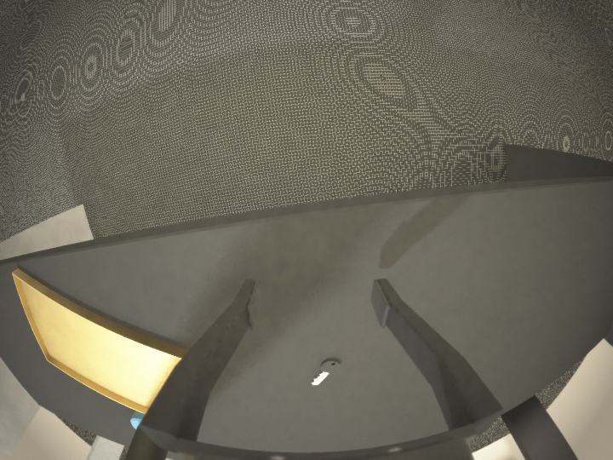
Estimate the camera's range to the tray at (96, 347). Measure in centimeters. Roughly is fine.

About 21 centimetres.

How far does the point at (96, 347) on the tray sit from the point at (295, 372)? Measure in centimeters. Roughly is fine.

Close to 25 centimetres.

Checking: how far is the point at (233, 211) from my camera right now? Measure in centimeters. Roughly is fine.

About 90 centimetres from the camera.

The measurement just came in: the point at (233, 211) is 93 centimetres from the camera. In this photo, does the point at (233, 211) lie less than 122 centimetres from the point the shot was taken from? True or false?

true

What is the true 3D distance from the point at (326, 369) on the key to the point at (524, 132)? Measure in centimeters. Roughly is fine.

It comes to 136 centimetres.

